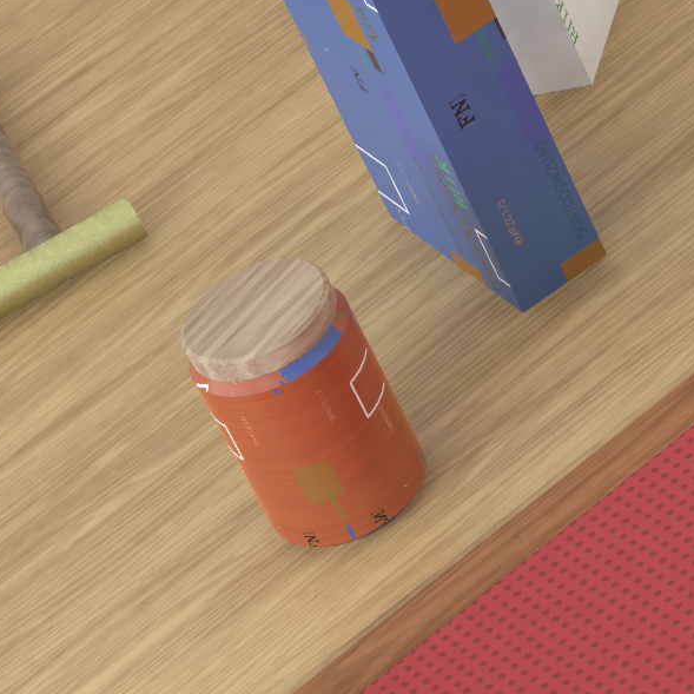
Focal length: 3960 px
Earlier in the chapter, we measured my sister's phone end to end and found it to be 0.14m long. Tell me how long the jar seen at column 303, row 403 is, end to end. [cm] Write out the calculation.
Depth ≈ 198.6 cm
Opposite edges: (234, 272), (371, 533)
Size in pixels = √((371 − 234)² + (533 − 272)²) = 295 px
Actual size = depth × size in pixels / focal length = 198.6 × 295 / 3960 = 14.8 cm
